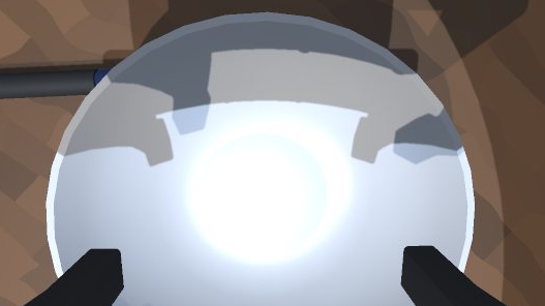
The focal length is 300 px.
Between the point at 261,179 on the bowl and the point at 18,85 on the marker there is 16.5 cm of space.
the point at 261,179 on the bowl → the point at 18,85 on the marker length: 16.5 cm
